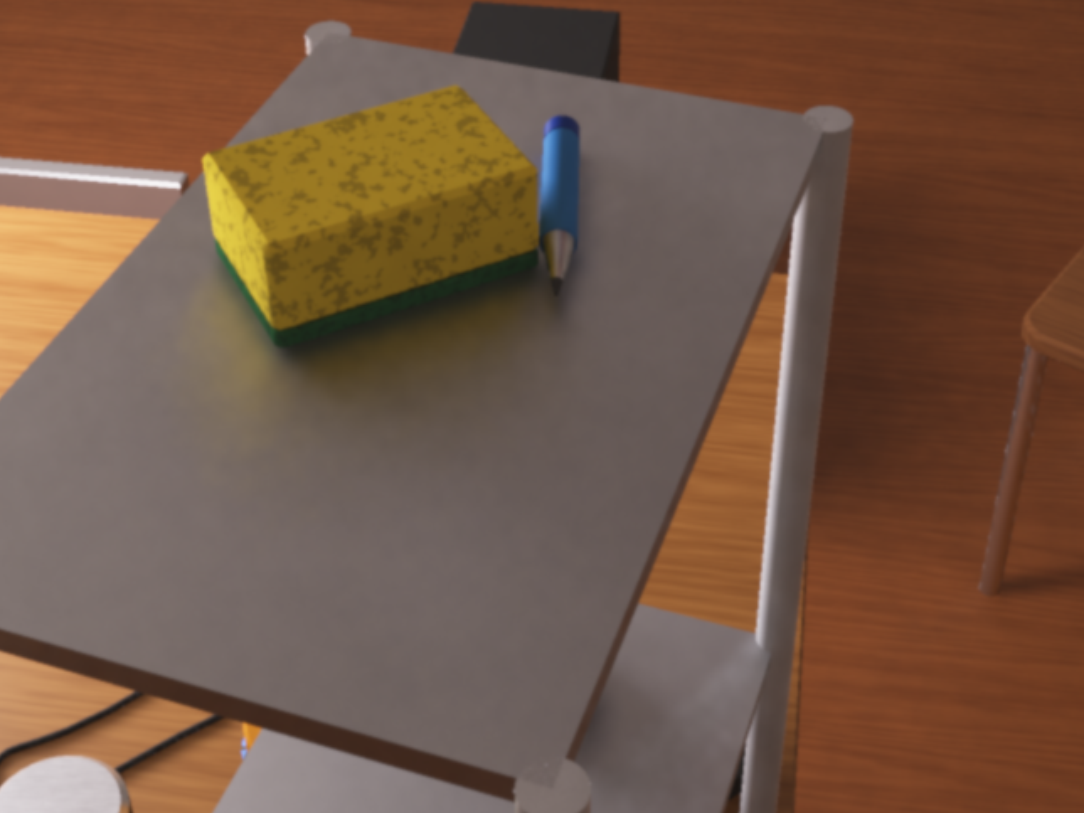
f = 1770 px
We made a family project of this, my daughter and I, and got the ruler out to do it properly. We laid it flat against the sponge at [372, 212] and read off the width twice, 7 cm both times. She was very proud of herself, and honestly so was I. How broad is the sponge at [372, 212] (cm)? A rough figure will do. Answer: 7
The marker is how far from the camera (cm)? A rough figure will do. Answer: 61
